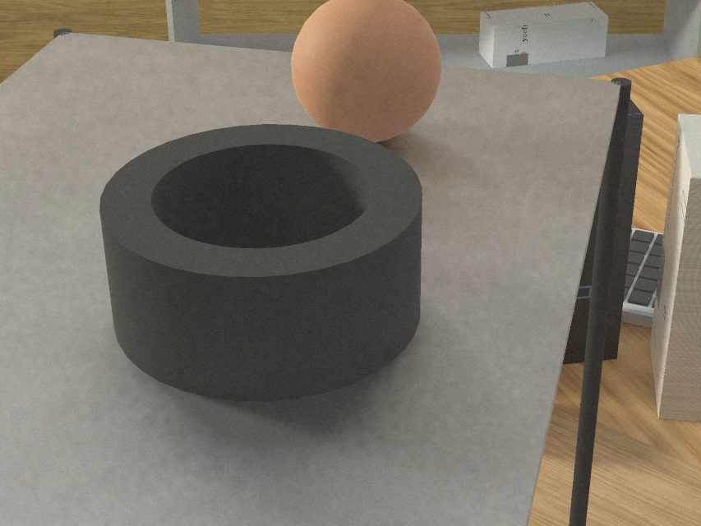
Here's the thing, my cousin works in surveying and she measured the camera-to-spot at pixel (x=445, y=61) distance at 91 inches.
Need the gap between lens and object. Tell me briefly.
Depth: 91 inches.

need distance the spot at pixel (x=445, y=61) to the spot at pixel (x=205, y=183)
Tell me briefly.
Straight line: 73.1 inches.

